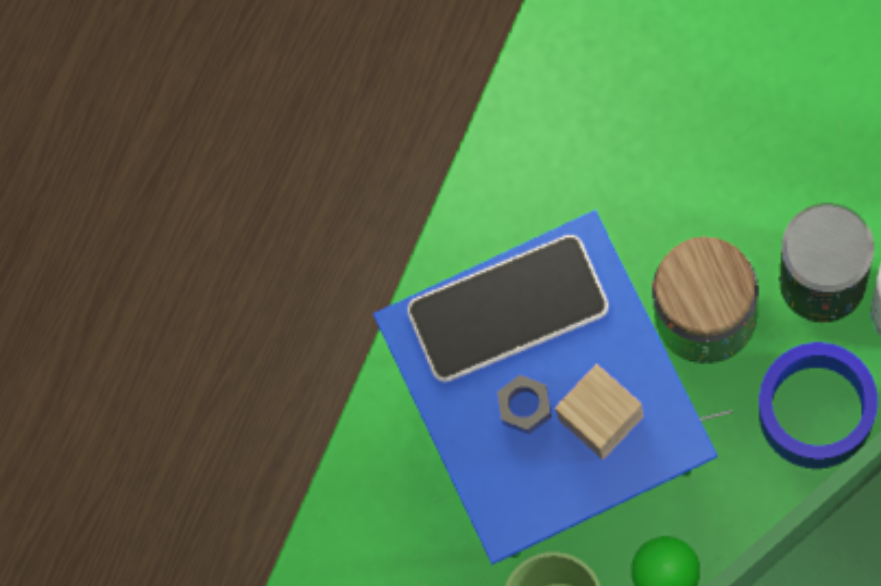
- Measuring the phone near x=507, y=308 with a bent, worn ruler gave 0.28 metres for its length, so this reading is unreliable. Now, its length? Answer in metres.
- Roughly 0.15 metres.
